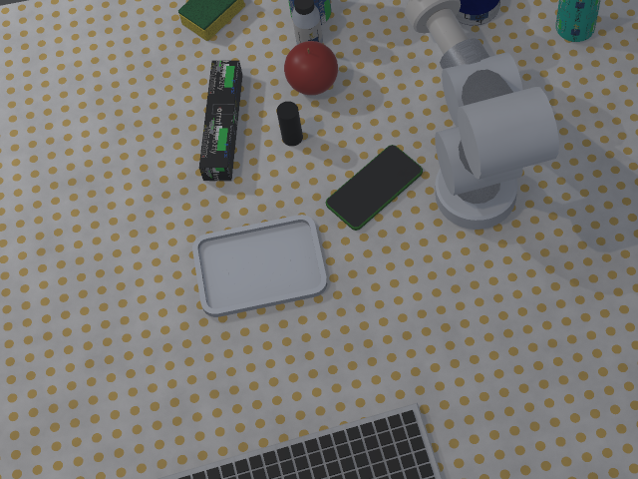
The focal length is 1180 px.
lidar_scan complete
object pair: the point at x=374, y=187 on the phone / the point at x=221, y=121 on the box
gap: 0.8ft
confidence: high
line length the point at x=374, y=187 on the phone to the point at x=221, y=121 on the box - 0.8ft
